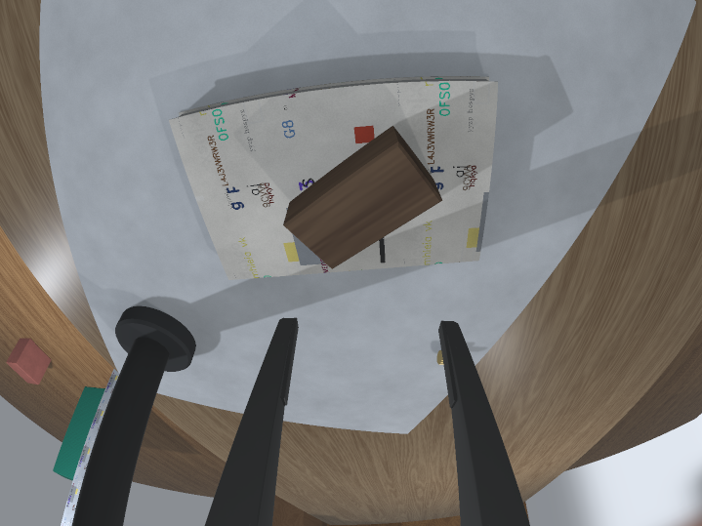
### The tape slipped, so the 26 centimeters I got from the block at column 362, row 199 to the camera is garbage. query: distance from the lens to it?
Around 18.1 centimeters

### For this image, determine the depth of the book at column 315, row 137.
Around 18.7 centimeters

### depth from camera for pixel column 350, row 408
Around 42.5 centimeters

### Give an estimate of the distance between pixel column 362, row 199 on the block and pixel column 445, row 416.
Around 38.7 centimeters

